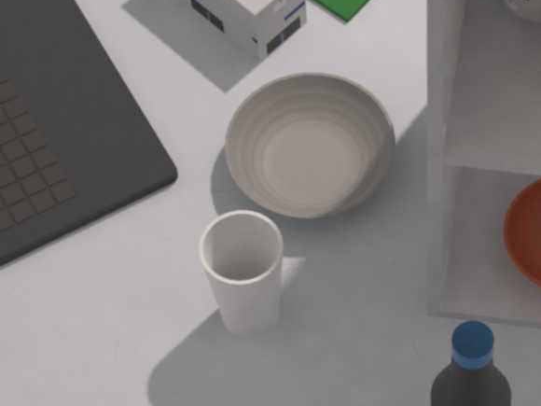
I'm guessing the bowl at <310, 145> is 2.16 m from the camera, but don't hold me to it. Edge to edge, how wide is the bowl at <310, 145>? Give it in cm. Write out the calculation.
Depth ~ 198.3 cm
Opposite edges: (225, 145), (395, 145)
Size in pixels = 395 - 225 = 170 px
Focal length ~ 2370 px
Physical size = depth * size in pixels / focal length = 198.3 * 170 / 2370 = 14.2 cm
